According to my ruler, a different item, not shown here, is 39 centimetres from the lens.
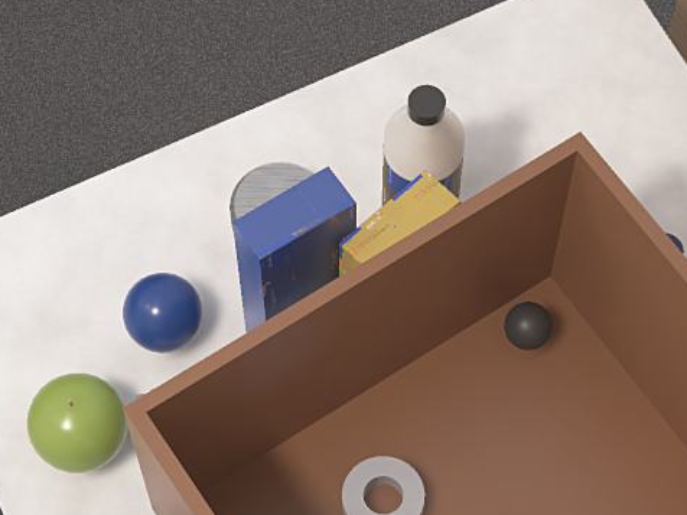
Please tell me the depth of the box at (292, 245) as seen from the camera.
Estimated at 143 centimetres.

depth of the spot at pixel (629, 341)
That's 155 centimetres.

